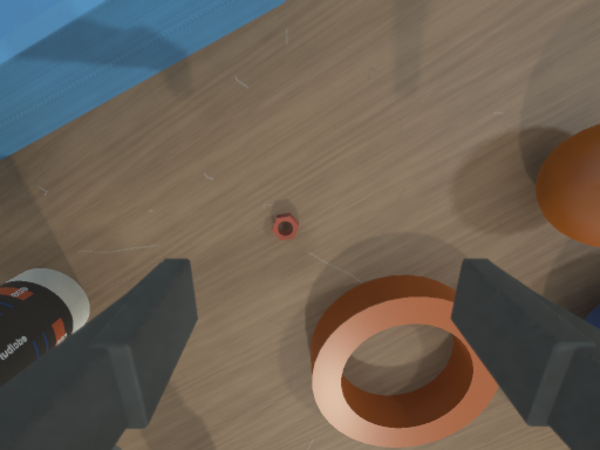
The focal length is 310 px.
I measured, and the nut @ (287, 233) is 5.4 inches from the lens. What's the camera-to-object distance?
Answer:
It's 5.4 inches.
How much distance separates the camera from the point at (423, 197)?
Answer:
5.4 inches.
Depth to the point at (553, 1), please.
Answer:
The camera is 4.5 inches from the point at (553, 1).
